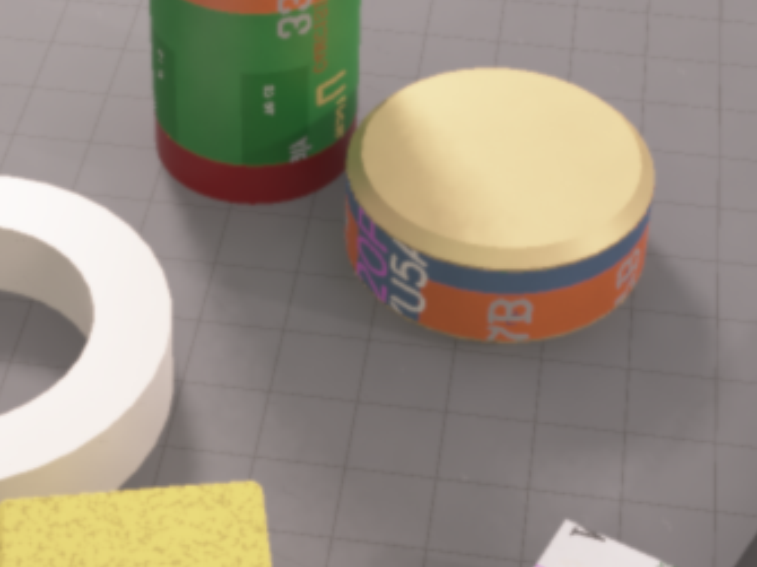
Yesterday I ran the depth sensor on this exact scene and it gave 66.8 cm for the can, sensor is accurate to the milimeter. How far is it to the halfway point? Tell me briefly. That comes to 33.4 cm.
